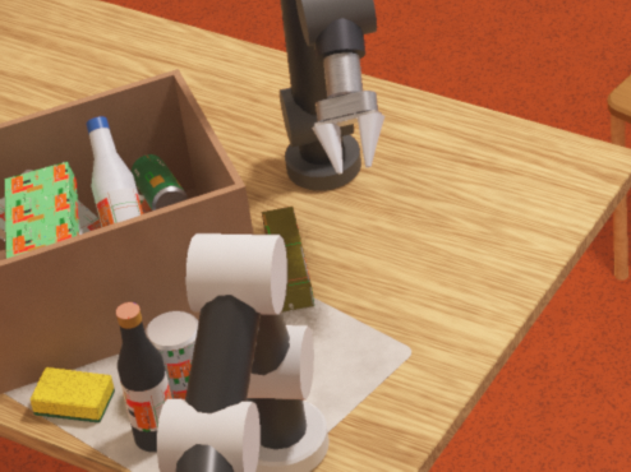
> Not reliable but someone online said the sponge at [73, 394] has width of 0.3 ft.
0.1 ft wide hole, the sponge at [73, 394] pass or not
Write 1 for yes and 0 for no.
0
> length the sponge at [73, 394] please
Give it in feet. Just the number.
0.3
